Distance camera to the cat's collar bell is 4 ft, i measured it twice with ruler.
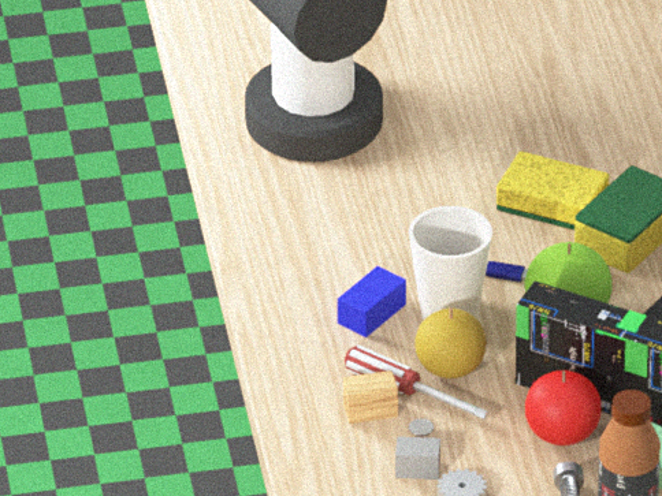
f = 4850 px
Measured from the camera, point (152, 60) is 19.4 ft away.
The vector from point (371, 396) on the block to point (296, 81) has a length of 1.3 ft.
